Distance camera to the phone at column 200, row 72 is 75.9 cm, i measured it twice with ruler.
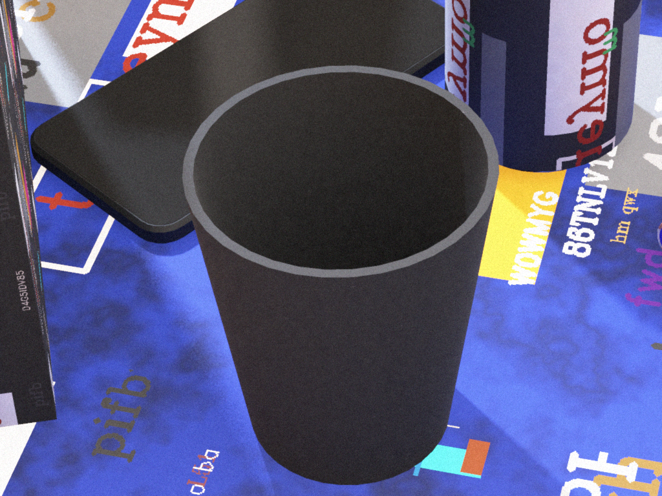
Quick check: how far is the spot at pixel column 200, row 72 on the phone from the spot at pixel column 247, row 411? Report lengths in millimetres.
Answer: 158
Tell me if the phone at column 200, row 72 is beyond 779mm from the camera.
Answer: Nope
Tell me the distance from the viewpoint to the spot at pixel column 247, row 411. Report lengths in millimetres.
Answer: 646
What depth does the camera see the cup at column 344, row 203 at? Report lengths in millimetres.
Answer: 644
